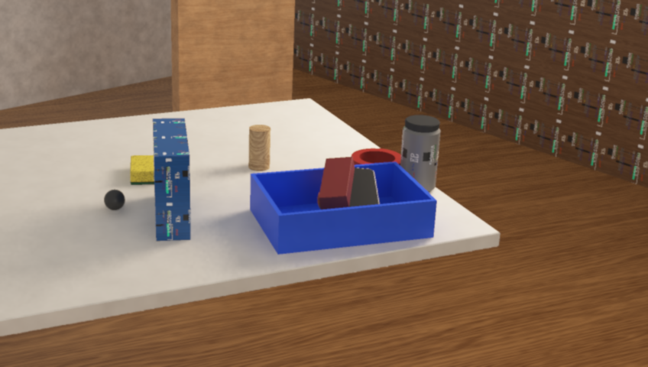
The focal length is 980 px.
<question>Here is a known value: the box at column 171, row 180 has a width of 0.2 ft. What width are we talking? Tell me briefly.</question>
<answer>0.2 ft</answer>
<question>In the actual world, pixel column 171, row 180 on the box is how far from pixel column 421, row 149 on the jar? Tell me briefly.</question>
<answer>1.7 ft</answer>
